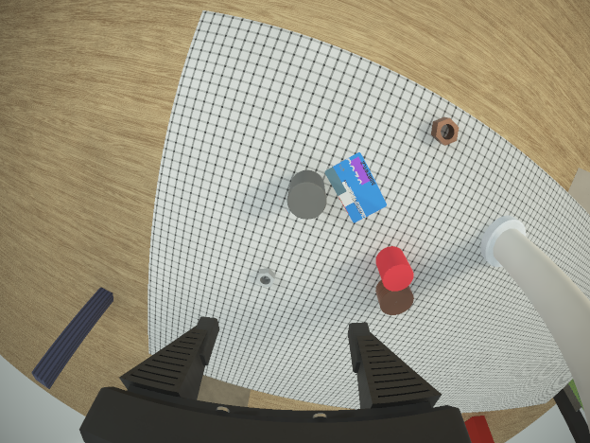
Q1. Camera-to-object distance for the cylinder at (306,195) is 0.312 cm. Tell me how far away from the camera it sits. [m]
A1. Roughly 0.312 m. The 0.312 cm figure must have the wrong number or unit.

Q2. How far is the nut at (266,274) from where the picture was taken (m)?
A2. about 0.413 m

